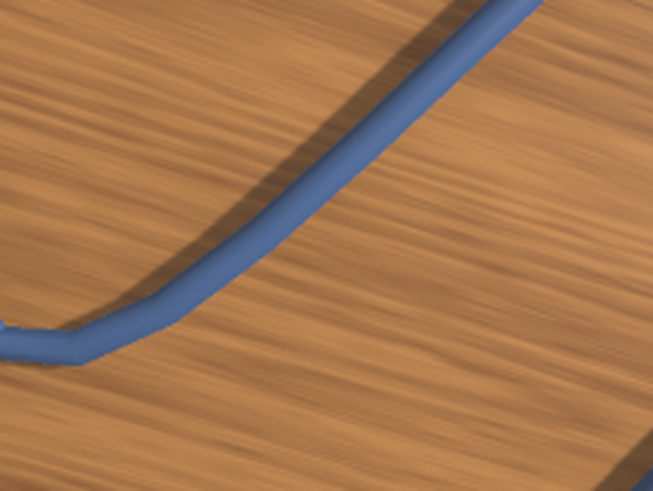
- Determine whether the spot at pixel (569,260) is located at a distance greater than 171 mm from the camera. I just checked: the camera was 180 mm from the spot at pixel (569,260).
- Yes
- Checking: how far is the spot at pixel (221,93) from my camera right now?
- 182 mm
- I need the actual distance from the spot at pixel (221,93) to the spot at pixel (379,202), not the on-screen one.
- 36 mm
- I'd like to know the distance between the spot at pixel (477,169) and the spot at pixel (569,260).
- 26 mm
